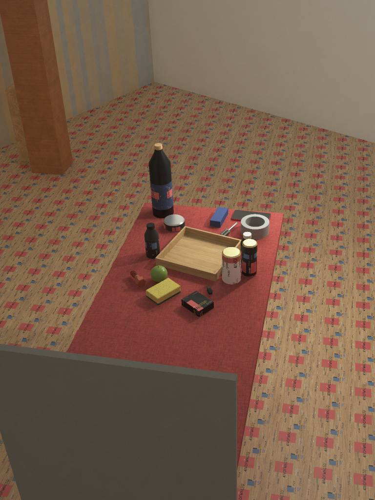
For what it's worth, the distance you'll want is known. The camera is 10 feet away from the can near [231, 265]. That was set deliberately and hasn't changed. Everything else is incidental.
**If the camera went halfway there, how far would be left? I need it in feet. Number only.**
5

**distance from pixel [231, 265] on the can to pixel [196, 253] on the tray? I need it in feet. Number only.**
1.1

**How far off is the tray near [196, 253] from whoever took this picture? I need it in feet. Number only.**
11

